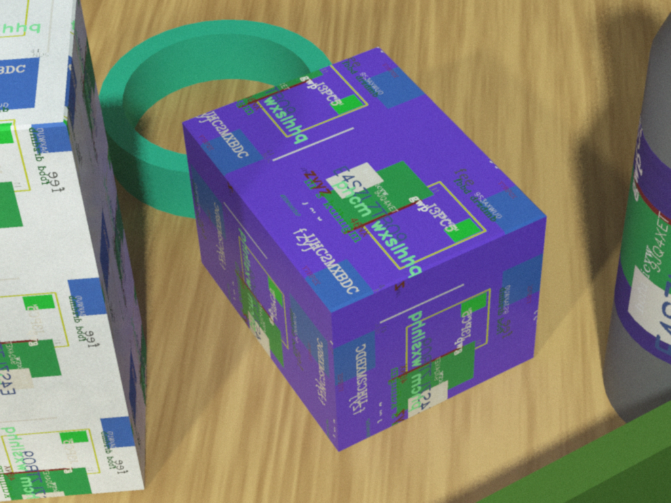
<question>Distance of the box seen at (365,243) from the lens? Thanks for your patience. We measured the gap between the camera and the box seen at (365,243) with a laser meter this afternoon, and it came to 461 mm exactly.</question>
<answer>461 mm</answer>
